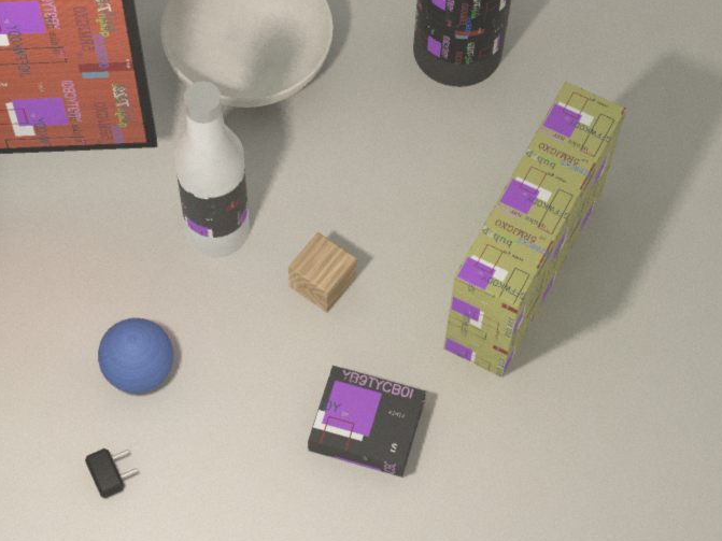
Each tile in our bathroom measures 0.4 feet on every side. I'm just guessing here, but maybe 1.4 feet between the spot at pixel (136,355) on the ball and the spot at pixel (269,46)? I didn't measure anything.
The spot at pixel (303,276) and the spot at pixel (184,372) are 0.5 feet apart.
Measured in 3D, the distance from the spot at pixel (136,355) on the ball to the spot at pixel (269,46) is 1.2 feet.
